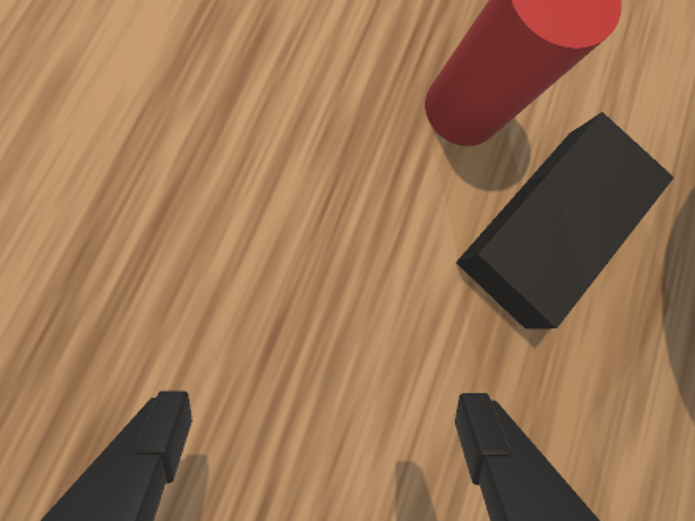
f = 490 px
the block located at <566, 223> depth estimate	7 in
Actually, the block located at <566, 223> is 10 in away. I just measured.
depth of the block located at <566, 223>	10 in
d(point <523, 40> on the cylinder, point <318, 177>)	5 in
